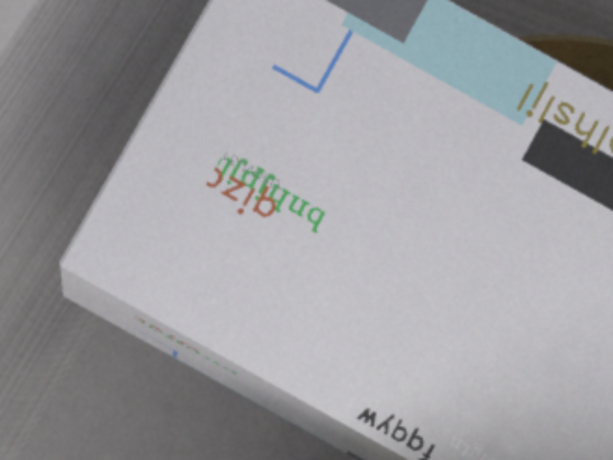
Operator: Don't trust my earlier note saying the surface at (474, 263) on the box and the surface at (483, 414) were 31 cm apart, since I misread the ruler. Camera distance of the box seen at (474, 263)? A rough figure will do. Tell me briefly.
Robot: Around 68 cm.
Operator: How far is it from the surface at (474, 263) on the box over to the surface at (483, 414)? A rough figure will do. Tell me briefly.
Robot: Just about 3 cm.
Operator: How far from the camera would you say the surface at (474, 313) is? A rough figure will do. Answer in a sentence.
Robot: It's roughly 68 cm from the lens.
